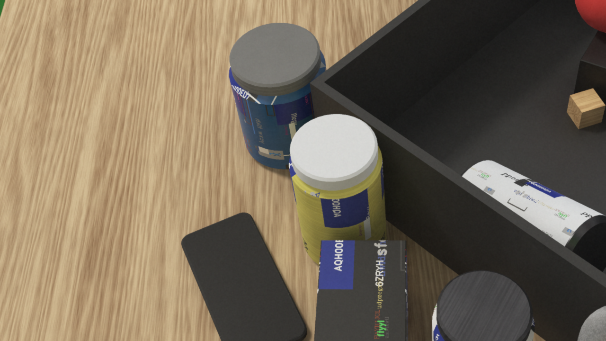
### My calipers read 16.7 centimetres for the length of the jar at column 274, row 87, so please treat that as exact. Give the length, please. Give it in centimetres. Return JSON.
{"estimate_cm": 16.7}

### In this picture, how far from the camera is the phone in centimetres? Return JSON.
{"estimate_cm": 95.9}

